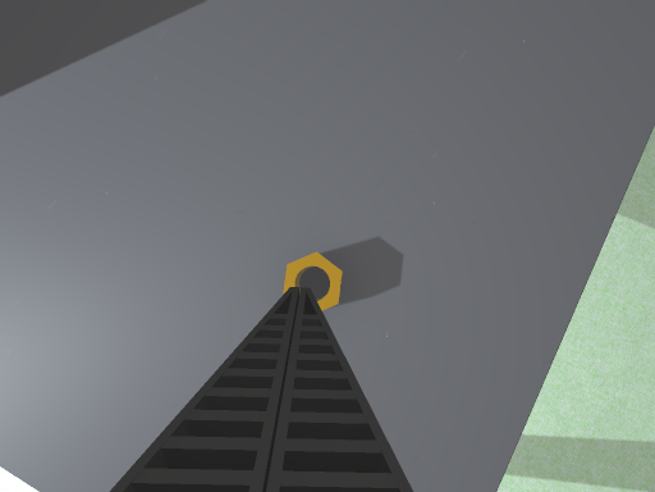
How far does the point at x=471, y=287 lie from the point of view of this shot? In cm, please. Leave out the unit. 20.8
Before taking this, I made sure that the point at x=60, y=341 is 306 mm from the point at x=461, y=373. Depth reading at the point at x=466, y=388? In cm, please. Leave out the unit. 20.1
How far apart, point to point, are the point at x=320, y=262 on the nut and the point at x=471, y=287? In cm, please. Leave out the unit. 11.2
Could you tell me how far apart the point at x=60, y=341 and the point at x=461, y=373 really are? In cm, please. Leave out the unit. 30.6
